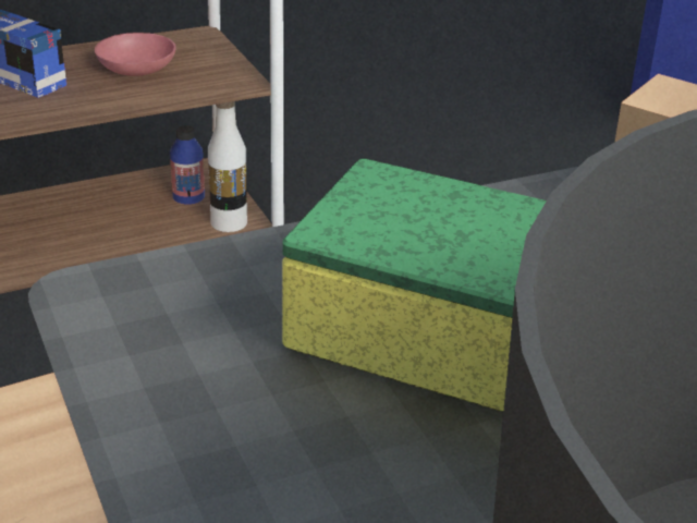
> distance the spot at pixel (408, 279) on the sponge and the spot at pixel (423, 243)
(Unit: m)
About 0.018 m apart.
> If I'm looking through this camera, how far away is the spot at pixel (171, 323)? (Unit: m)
Maybe 0.378 m.
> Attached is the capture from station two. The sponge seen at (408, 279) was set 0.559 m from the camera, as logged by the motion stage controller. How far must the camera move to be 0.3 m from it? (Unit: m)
Going by the figure you gave, it's 0.259 m.
